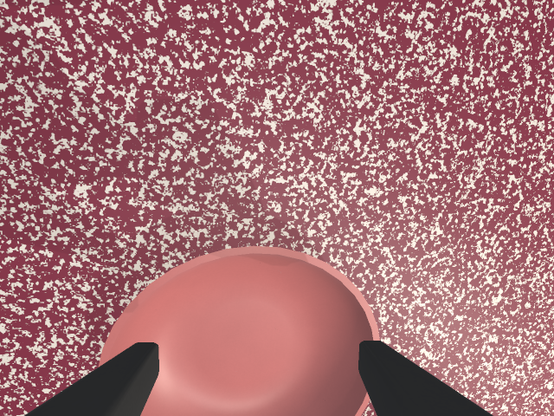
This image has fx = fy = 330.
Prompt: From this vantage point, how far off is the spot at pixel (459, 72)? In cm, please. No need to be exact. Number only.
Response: 16

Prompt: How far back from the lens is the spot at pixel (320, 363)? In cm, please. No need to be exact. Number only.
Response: 17

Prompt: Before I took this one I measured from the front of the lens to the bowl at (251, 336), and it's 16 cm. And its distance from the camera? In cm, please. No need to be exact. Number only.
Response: 16

